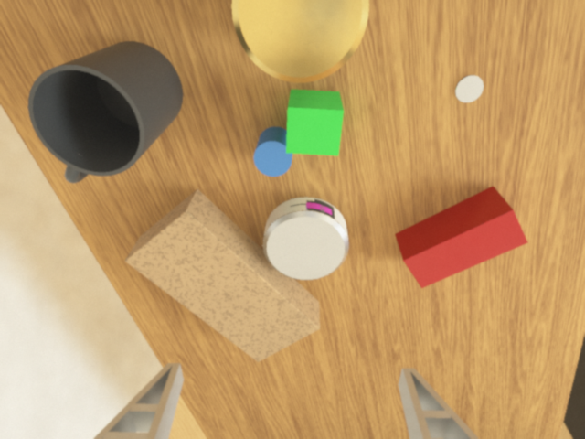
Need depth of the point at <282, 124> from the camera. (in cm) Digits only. 35.5
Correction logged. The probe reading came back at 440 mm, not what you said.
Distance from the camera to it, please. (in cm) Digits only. 44
